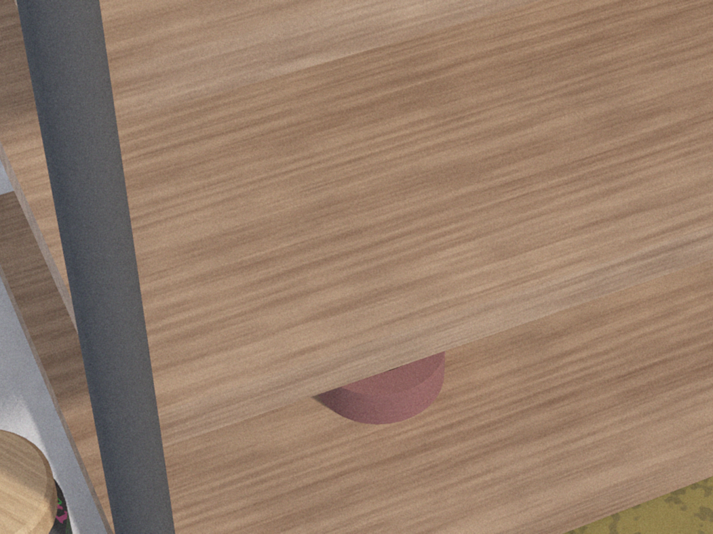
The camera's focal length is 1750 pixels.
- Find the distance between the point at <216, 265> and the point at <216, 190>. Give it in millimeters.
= 37
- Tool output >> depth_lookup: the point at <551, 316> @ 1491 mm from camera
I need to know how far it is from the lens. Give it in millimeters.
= 1491
